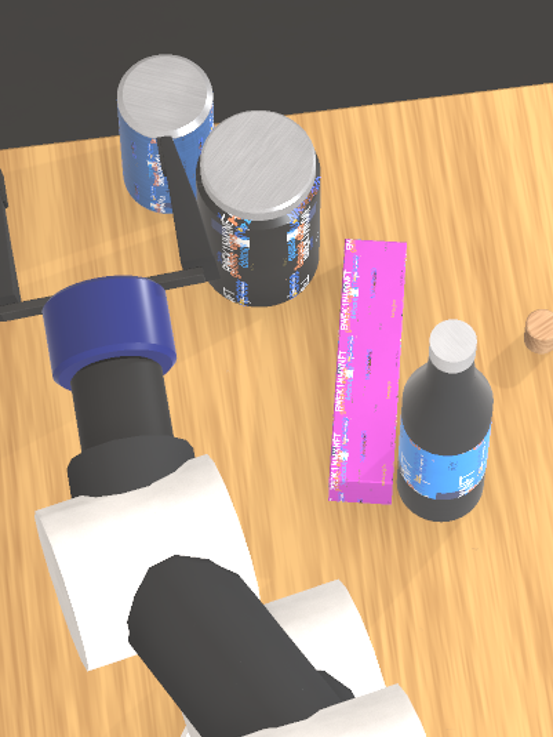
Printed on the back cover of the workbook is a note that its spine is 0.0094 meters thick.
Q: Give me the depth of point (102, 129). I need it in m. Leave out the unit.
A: 3.55
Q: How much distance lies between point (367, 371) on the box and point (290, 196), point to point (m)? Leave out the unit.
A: 0.15
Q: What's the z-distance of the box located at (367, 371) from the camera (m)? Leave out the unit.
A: 2.69
